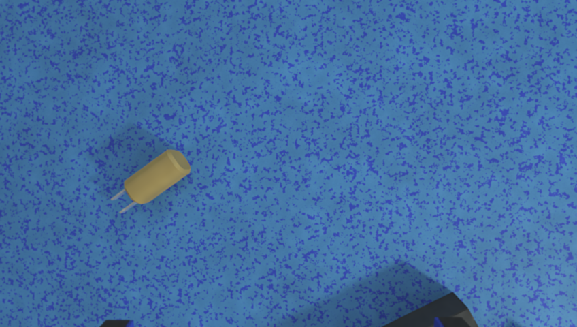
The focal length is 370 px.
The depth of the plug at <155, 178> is 28.3 cm.
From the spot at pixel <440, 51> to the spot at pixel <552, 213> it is 14.9 cm.
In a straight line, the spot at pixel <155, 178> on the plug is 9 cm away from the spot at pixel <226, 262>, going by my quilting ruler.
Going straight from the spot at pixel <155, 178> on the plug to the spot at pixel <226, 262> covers 9 cm.
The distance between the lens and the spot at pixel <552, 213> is 28.1 cm.
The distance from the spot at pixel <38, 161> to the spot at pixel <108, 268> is 11.1 cm.
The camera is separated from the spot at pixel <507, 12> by 28.3 cm.
